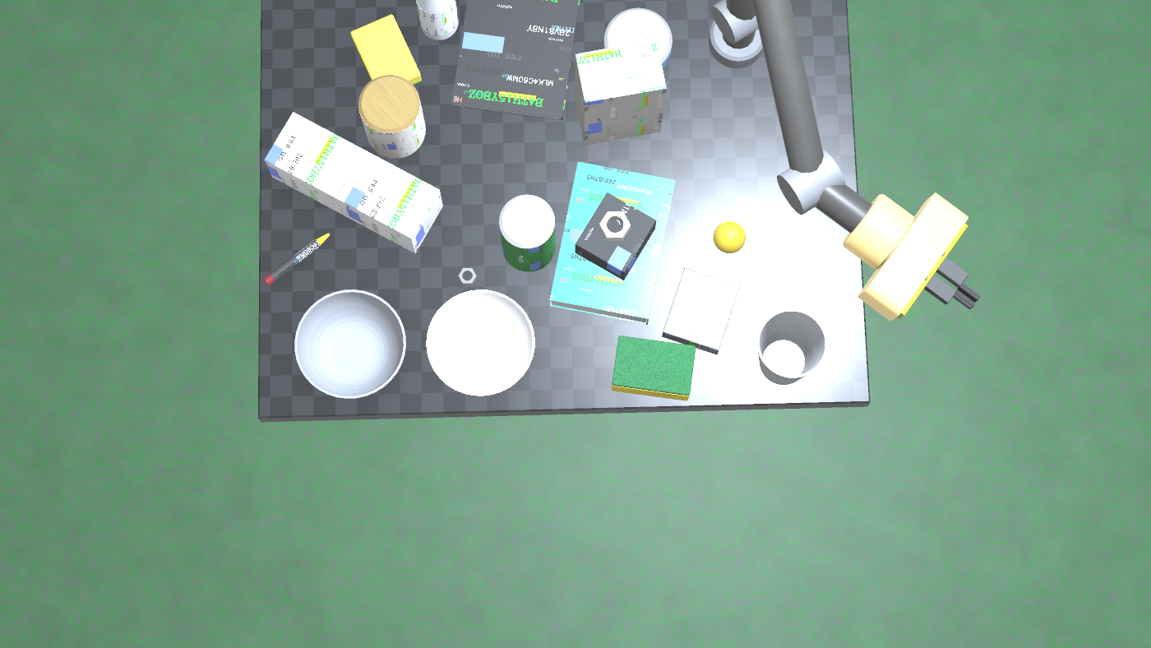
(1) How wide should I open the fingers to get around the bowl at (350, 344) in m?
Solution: 0.13
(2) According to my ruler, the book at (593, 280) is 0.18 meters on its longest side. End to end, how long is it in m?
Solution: 0.18
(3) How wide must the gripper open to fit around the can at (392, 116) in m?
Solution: 0.07
